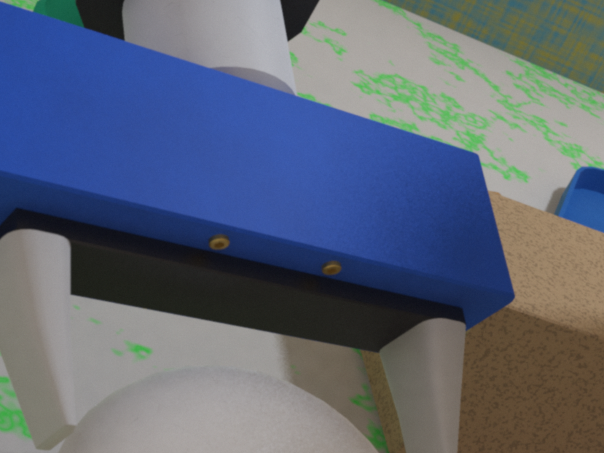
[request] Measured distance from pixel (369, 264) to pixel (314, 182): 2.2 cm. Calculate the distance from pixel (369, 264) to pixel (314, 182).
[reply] 2.2 cm
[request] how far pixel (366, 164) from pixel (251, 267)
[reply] 4.4 cm
